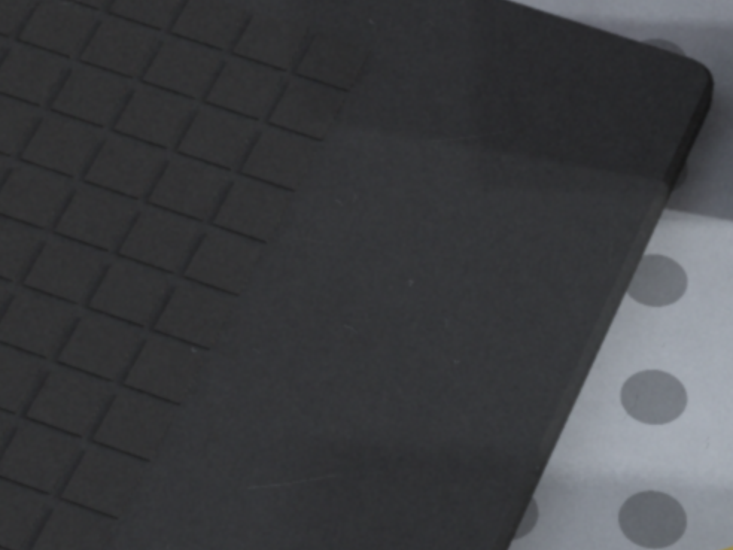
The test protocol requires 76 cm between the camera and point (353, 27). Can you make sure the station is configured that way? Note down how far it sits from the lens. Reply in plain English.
Roughly 102.4 cm from the viewpoint.
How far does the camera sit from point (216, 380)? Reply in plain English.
Looks like 95.1 cm.
